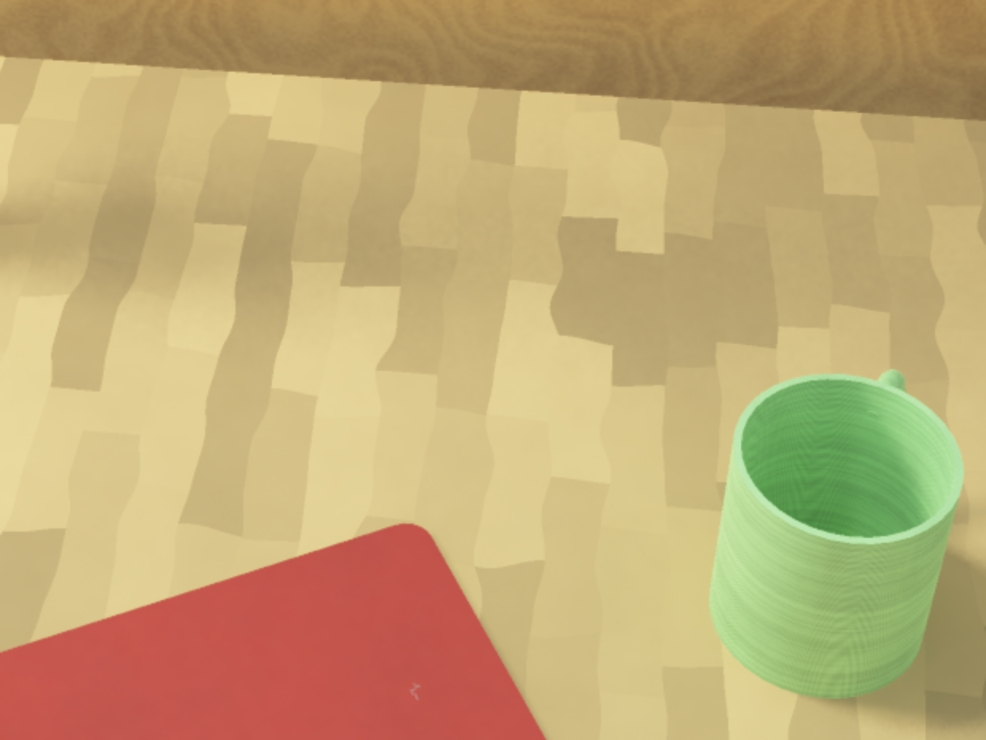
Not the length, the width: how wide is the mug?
85 mm.
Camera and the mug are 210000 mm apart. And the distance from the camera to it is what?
210000 mm can't be right. It looks like about 929 mm.
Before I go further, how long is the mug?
129 mm.
